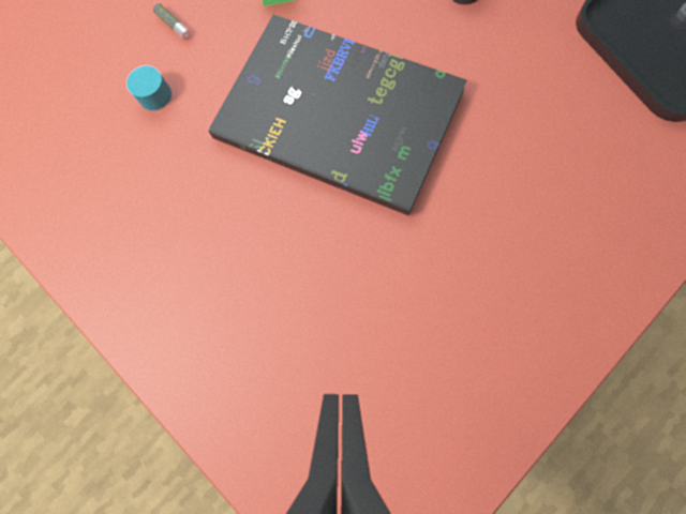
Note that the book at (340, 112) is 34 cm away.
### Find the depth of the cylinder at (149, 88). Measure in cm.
35

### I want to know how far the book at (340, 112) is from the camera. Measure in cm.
34

